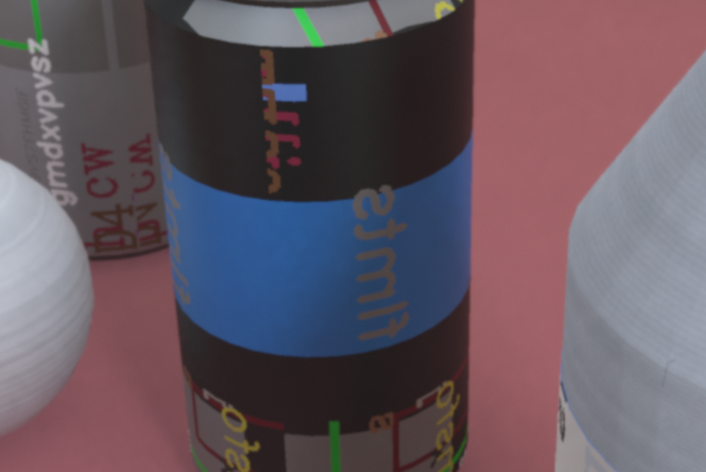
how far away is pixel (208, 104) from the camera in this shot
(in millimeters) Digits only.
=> 270
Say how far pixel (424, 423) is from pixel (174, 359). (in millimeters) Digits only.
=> 89
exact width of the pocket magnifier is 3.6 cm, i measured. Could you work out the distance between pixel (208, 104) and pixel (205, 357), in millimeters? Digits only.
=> 58
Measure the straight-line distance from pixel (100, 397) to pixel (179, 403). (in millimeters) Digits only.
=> 19
